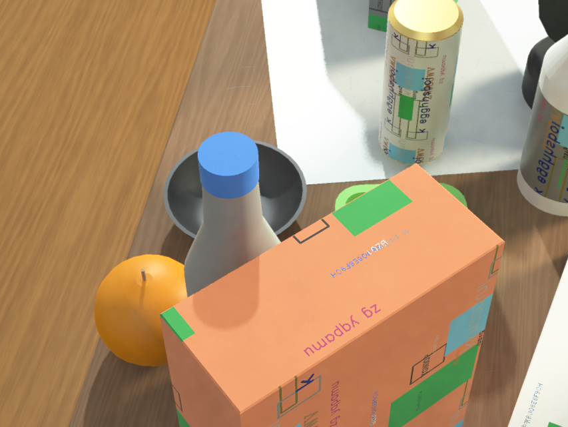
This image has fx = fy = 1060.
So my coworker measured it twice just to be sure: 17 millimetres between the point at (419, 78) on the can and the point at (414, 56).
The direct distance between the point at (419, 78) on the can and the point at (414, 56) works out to 17 millimetres.
